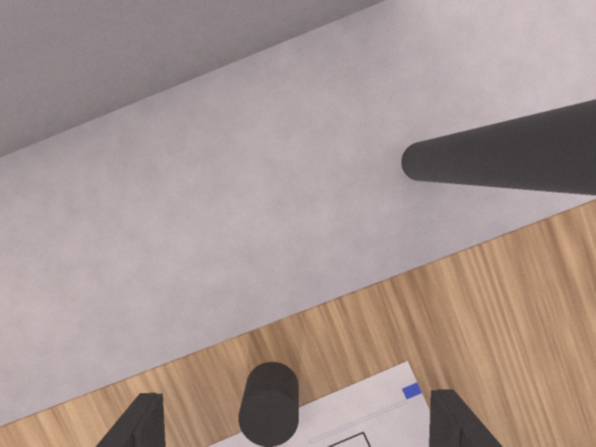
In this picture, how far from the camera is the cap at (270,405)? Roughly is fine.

13 cm

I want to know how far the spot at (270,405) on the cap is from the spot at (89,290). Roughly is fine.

100 cm

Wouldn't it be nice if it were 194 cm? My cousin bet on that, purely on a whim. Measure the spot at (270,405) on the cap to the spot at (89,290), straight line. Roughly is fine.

100 cm

